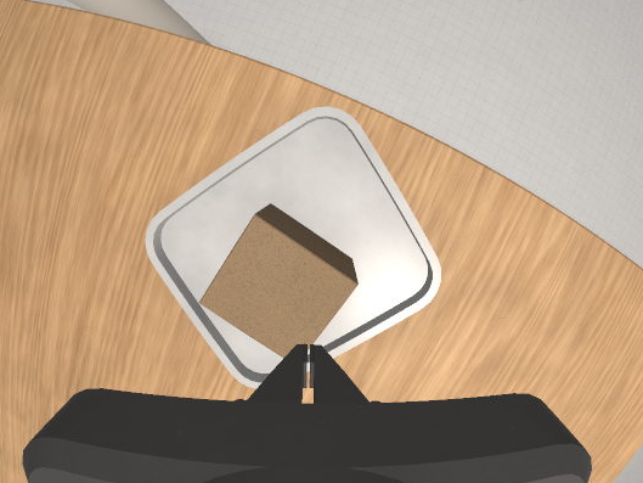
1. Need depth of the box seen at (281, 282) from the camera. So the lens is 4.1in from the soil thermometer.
around 9.1in
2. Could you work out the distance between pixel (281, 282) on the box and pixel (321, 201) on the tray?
around 3.2in
